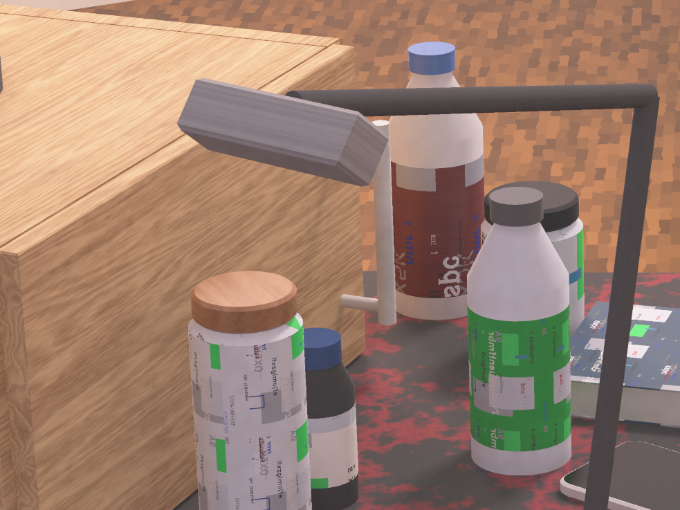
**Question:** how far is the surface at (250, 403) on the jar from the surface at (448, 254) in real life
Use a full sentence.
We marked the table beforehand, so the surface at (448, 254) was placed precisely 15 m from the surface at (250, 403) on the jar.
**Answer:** Roughly 0.38 m. The 15 m figure must have the wrong number or unit.

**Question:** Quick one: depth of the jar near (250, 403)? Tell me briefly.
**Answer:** Looks like 1.52 m.

